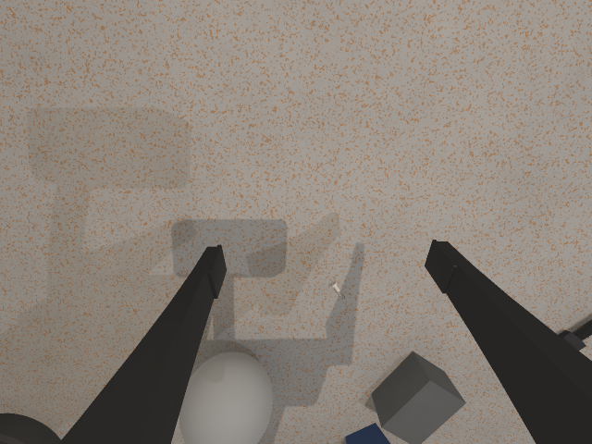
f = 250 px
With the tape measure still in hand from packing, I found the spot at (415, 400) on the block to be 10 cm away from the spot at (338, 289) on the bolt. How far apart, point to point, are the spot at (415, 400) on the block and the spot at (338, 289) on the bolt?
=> 10 cm.
